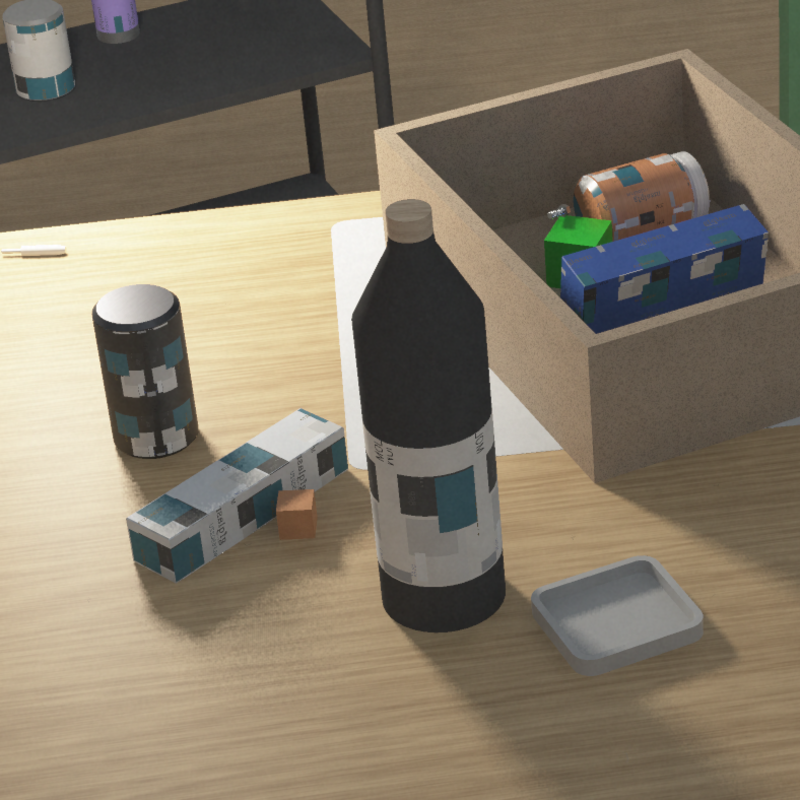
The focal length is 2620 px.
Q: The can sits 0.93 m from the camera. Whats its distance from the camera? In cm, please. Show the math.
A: Depth ≈ 93.0 cm (given)
Answer: 93.0 cm
